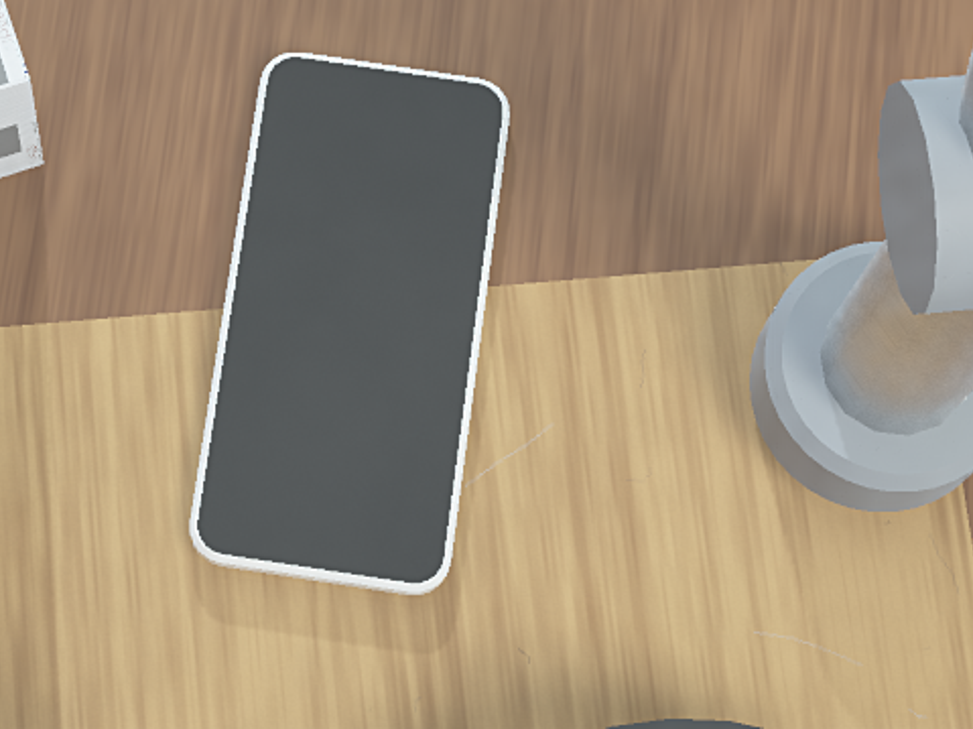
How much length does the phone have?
Maybe 14.8cm.

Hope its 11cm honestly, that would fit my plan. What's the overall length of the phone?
14.8cm end to end.

